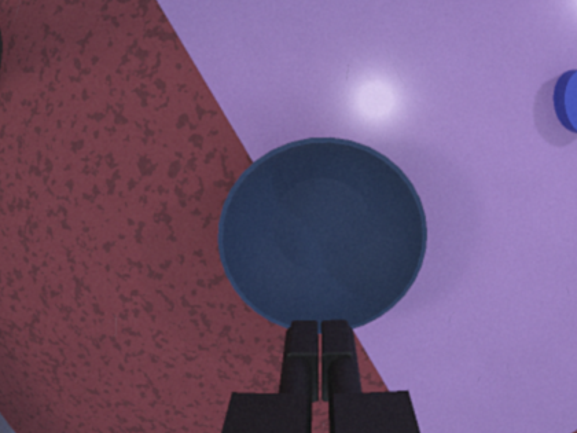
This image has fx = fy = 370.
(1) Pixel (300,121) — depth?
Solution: Pixel (300,121) has a depth from the camera of 23.5 centimeters.
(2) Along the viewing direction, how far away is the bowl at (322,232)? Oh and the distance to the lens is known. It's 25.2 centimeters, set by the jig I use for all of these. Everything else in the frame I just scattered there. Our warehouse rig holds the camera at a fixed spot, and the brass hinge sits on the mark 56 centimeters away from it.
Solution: The bowl at (322,232) is at a depth of 25.2 centimeters.
